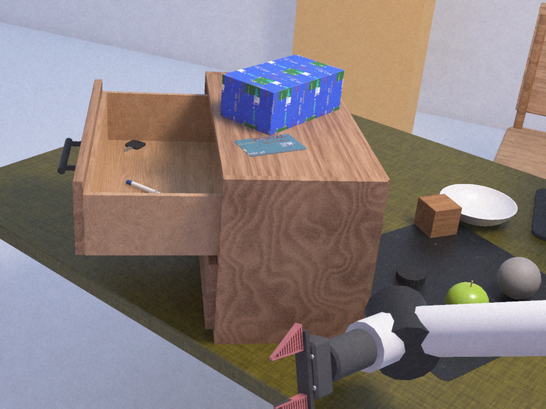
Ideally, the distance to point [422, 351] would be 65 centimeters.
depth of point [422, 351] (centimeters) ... 88.6
